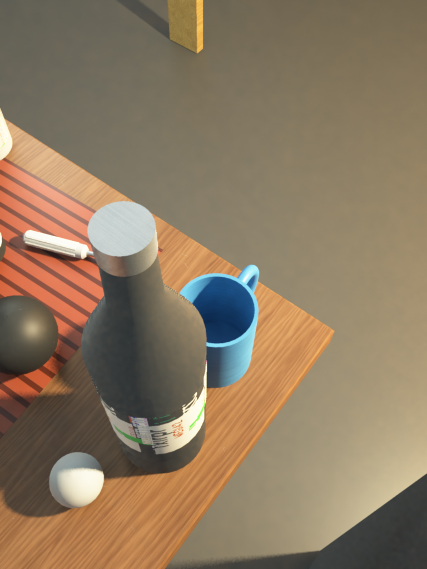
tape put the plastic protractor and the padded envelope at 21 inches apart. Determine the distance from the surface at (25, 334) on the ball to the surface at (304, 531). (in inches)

Around 42.2 inches.

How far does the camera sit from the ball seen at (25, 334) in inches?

Around 19.6 inches.

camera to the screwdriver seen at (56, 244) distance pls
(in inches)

Around 23.7 inches.

